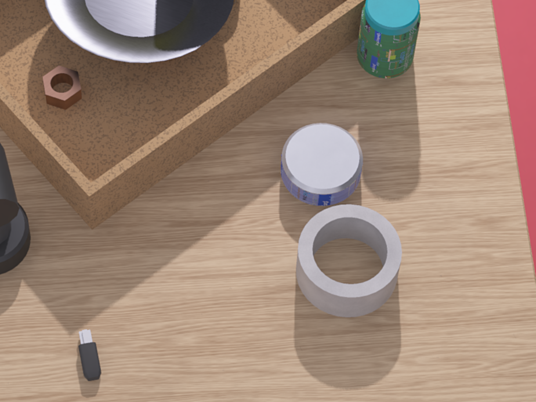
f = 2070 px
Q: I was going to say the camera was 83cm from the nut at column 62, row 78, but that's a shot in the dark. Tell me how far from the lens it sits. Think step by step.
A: True size ≈ 3.9 cm
Edges: (45, 90), (80, 84)
Size in pixels = √((80 - 45)² + (90 - 84)²) = 36 px
Depth = focal length · true size / size in pixels = 2070 · 3.9 / 36 = 224.2 cm
